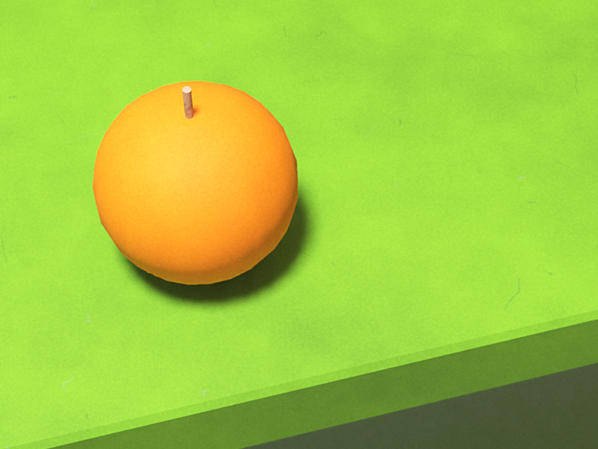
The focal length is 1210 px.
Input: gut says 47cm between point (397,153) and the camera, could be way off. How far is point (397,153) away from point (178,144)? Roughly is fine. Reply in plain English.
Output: The straight-line distance between point (397,153) and point (178,144) is 10cm.
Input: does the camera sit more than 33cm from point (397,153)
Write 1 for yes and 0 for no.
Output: 1
